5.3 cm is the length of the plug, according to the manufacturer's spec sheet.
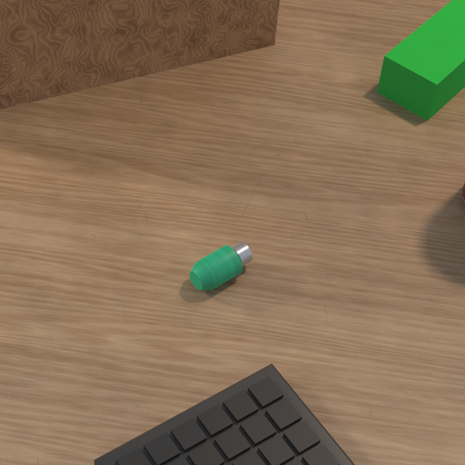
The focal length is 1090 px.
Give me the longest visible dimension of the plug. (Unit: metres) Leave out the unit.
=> 0.053
